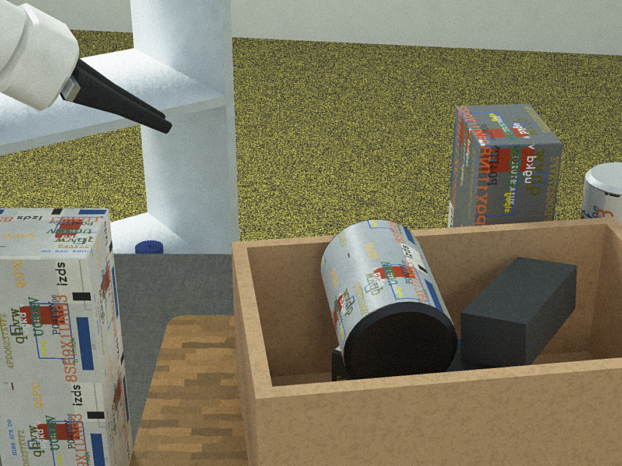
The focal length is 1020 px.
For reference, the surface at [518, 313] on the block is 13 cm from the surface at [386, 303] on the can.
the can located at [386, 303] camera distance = 81 cm
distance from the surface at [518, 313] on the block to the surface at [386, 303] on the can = 13 cm
